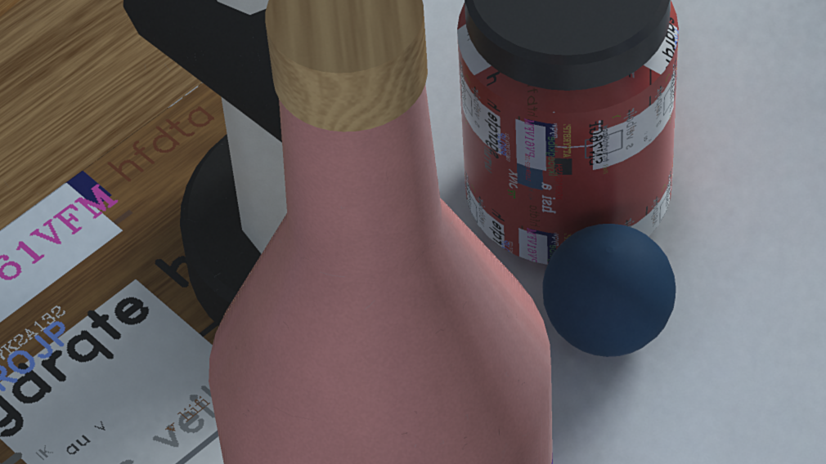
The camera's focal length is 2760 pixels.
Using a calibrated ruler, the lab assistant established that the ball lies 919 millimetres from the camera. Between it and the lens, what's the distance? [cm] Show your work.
Depth ≈ 91.9 cm (as stated)
Answer: 91.9 cm
